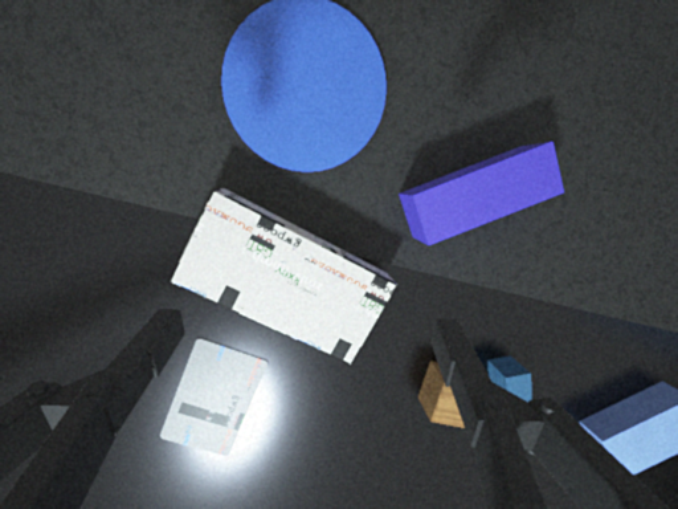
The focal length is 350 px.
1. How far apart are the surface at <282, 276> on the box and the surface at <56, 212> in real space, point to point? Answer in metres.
0.153 meters.
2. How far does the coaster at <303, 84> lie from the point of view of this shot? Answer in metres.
0.22 meters.
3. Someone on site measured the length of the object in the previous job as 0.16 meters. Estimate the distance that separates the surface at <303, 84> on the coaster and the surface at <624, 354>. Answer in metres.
0.325 meters.
